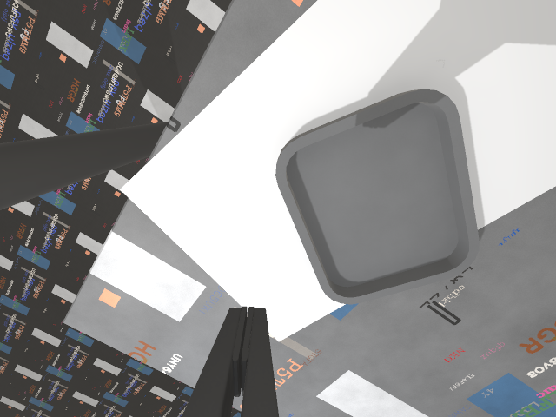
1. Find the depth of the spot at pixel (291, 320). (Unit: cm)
25.8 centimeters
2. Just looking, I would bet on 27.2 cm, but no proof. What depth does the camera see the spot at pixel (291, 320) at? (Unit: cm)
25.8 centimeters
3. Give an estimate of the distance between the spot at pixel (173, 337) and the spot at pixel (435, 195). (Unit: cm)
28.3 centimeters
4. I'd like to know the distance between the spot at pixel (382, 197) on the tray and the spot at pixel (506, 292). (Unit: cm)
15.2 centimeters
